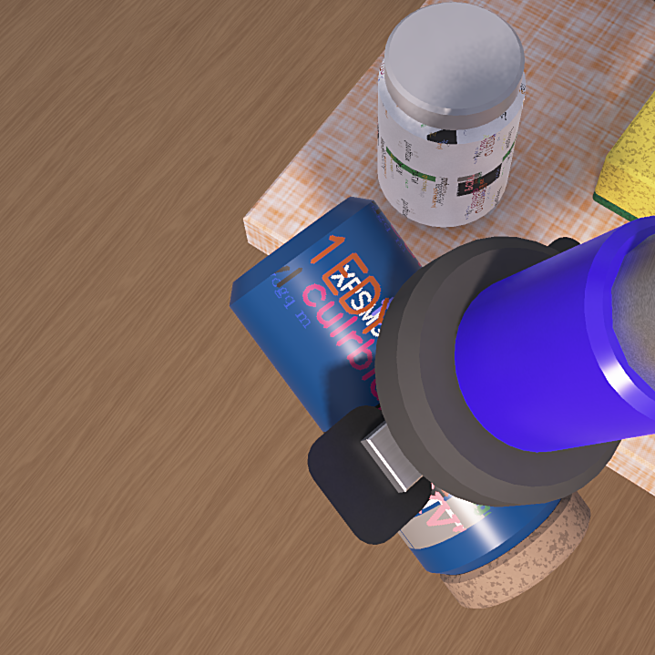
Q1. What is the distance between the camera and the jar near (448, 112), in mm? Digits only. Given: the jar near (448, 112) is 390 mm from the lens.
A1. 390

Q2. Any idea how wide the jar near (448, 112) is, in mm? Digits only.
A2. 52

